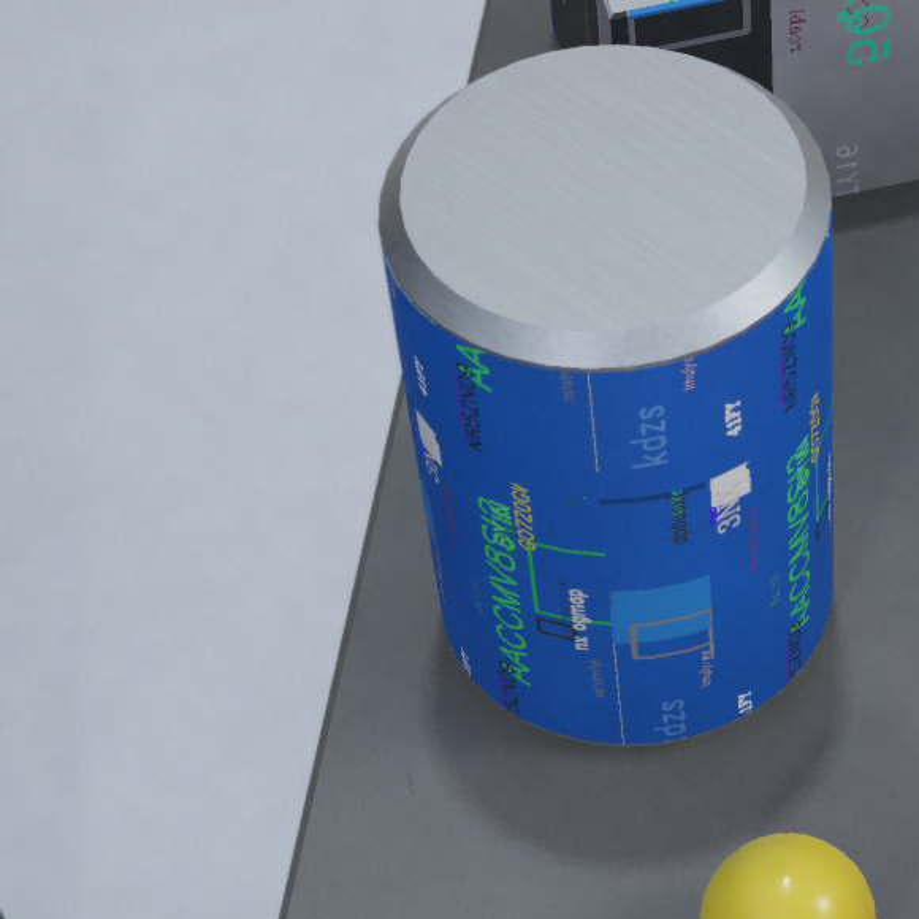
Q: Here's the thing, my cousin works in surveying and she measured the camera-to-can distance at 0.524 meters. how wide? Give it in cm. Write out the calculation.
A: Depth = 52.4 cm (given)
Endpoints: (406, 398), (832, 393)
Size in the image = sqrt((832 - 406)^2 + (398 - 393)^2) = 426 px
Focal length ≈ 3110 px
True size = depth * size in the image / focal length = 52.4 * 426 / 3110 = 7.2 cm
